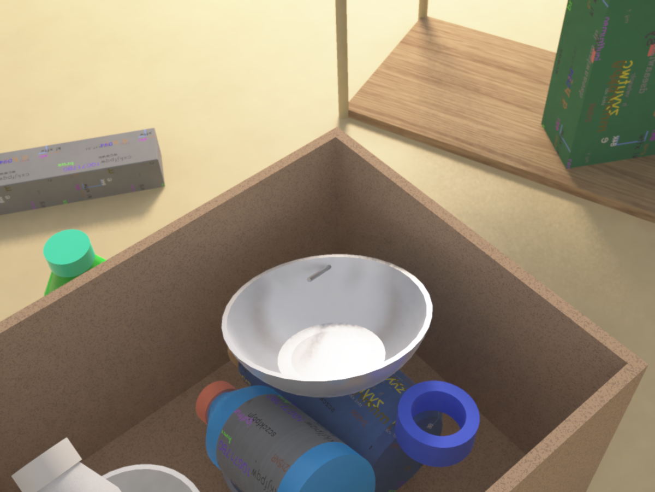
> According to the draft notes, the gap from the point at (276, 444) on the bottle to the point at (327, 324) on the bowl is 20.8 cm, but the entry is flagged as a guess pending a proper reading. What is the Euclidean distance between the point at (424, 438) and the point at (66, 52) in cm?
67.8
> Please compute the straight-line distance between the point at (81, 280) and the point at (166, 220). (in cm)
26.7
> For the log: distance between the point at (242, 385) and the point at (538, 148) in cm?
37
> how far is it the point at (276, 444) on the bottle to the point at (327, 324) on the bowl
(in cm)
10.7
